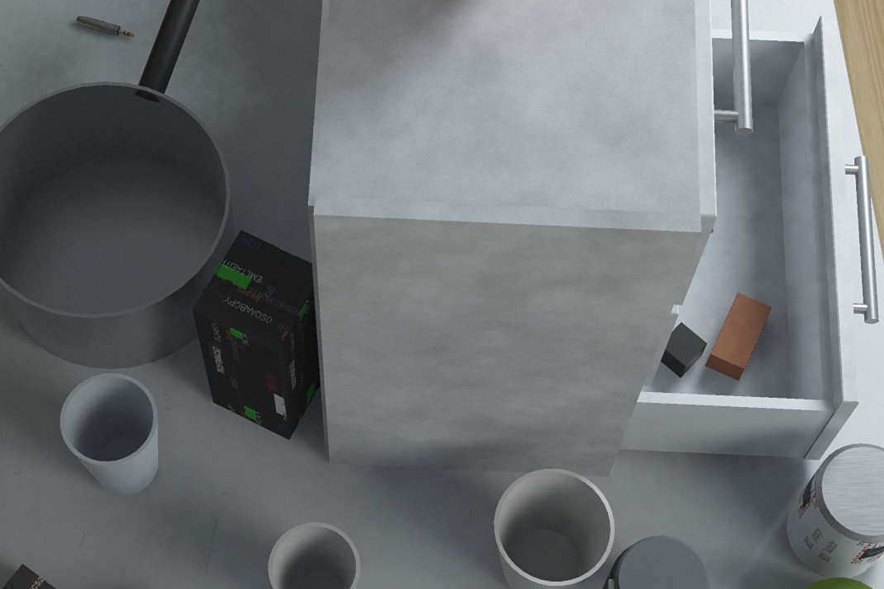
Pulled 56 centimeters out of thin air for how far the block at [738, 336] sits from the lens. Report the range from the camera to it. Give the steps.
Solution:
True size ≈ 2.9 cm
Edge pixels: (721, 329), (755, 344)
Size in pixels = √((755 - 721)² + (344 - 329)²) = 37 px
Focal length ≈ 1890 px
Distance = focal length · true size / size in pixels = 1890 · 2.9 / 37 = 148.1 cm
